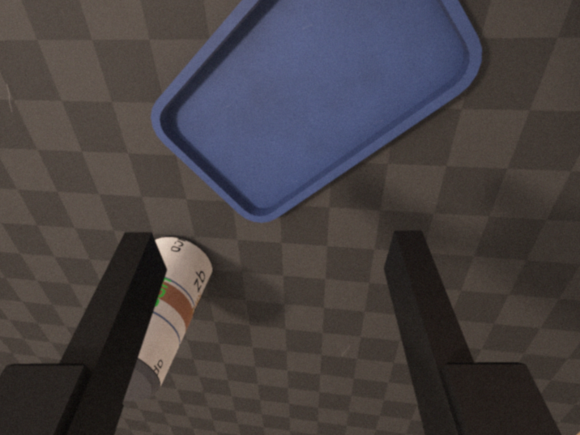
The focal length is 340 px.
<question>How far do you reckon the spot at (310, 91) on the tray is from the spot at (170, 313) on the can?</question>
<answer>19 cm or so.</answer>
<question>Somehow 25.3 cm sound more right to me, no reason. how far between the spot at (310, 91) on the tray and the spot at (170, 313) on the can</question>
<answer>The distance is about 19 cm.</answer>
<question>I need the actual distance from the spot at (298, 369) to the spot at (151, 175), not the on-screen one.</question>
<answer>Estimated: 28.7 cm.</answer>
